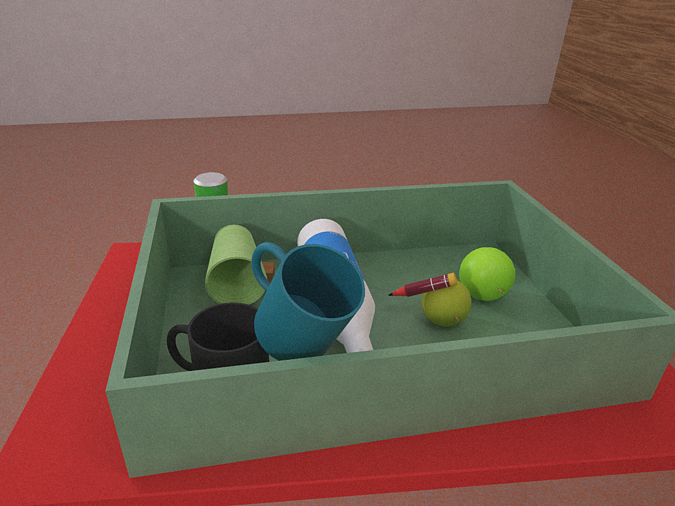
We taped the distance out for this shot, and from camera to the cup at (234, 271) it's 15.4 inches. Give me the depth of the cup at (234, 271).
15.4 inches
